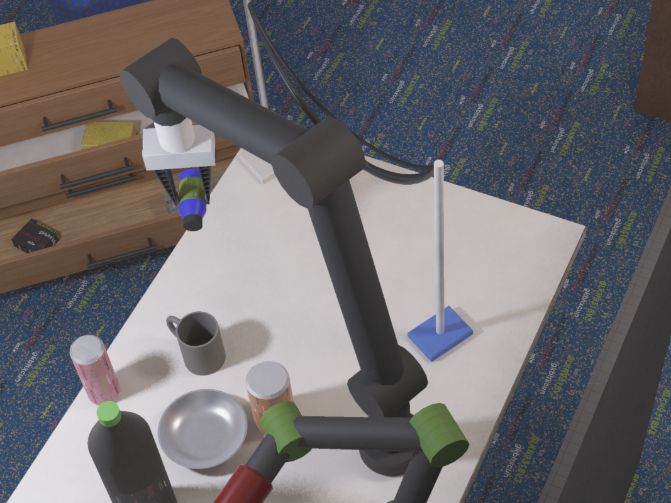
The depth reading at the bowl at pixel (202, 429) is 2.1 metres.
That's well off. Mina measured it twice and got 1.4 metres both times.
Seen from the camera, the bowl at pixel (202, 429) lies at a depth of 1.4 metres.
